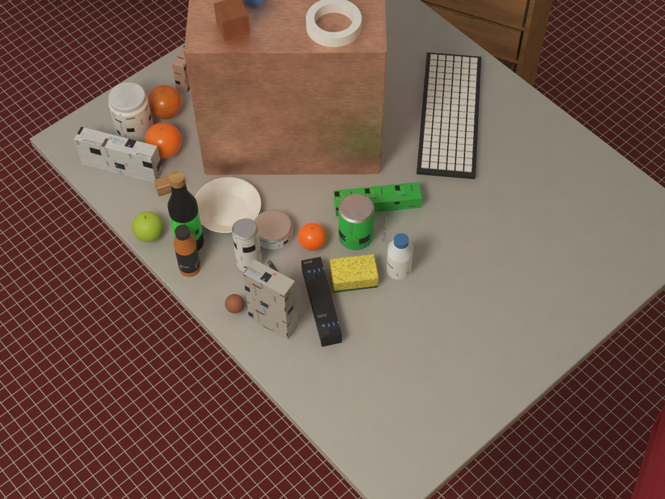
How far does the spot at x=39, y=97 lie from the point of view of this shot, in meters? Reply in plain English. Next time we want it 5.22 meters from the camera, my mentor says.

It's about 3.73 m away.

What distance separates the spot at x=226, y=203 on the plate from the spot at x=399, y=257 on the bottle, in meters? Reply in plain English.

~0.42 m

